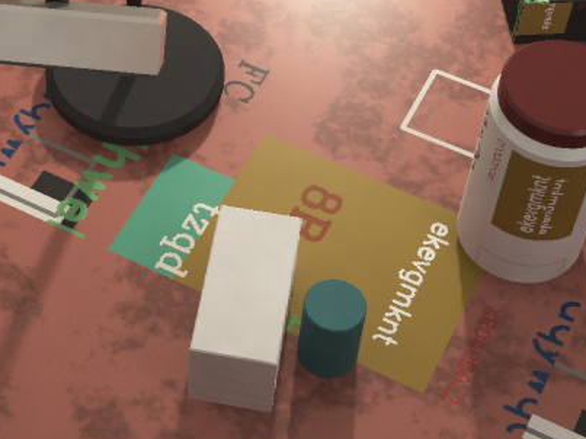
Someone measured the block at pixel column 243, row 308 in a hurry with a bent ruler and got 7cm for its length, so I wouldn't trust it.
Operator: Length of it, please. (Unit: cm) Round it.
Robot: 11cm
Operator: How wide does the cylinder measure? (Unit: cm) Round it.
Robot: 3cm
